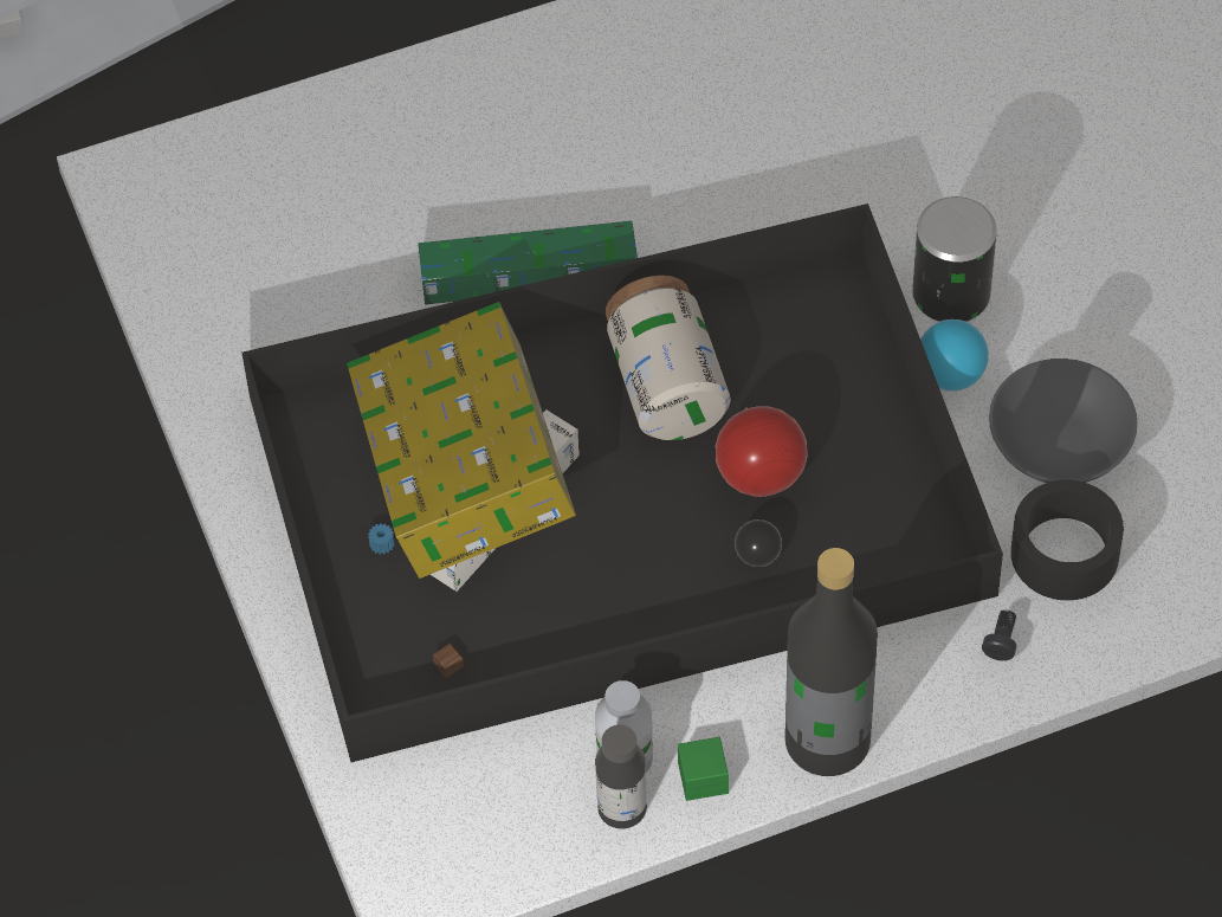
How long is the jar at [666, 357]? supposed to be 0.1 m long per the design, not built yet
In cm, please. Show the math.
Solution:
Distance from the camera ≈ 371.4 cm
Opposite edges: (638, 279), (693, 435)
Span in the image = √((693 − 638)² + (435 − 279)²) = 165 px
Focal length ≈ 4040 px
True span = distance from the camera × span in the image ÷ focal length = 371.4 × 165 ÷ 4040 = 15.2 cm
